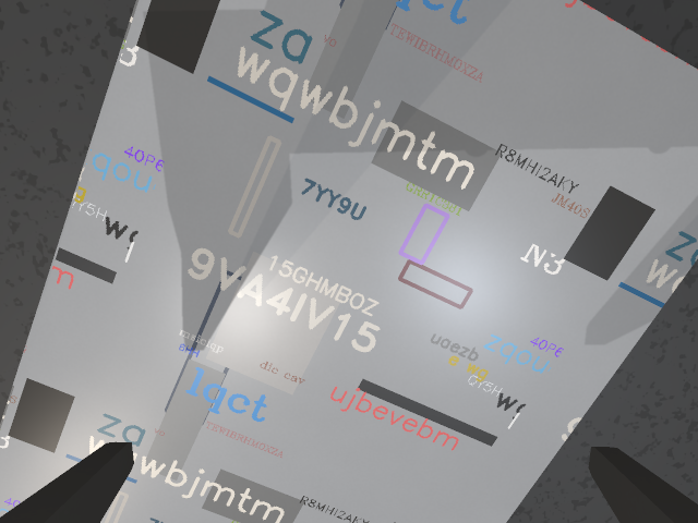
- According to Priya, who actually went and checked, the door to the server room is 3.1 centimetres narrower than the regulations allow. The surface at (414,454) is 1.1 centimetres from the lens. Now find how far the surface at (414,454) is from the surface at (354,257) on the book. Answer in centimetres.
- Straight line: 6.6 centimetres.
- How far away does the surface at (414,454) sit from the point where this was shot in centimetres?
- 1.1 centimetres can't be right. It looks like about 14.2 centimetres.
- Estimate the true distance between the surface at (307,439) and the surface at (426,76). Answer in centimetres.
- Roughly 10.7 centimetres.
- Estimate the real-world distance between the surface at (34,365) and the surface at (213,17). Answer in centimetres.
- 10.8 centimetres or so.
